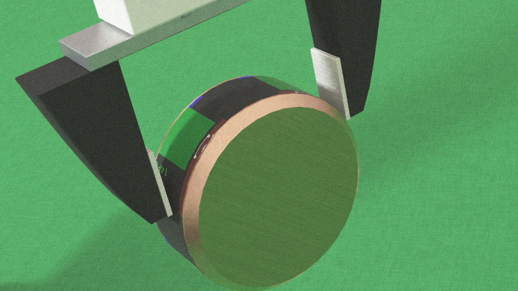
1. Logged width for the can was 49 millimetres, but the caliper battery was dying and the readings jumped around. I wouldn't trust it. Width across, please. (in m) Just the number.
0.086
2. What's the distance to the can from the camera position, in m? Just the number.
0.362
